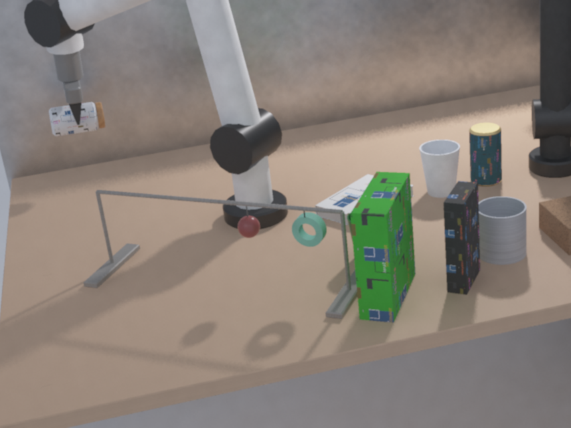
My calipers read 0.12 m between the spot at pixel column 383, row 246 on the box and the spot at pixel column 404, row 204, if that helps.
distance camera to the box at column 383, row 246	1.61 m
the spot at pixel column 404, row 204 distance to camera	1.7 m
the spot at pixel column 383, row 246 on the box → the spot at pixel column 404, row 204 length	0.12 m
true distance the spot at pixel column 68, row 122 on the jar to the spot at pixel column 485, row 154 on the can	0.92 m
